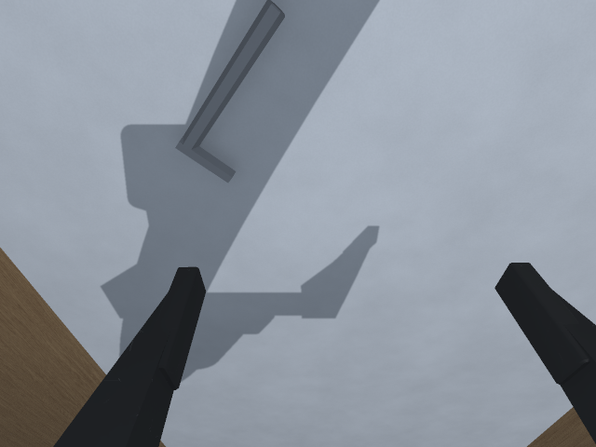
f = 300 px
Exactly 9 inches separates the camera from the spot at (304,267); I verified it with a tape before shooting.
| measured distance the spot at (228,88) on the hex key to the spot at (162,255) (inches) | 5 |
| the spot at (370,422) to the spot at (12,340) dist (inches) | 94 |
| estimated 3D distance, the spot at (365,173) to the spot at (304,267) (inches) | 3 |
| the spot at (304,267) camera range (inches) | 9 |
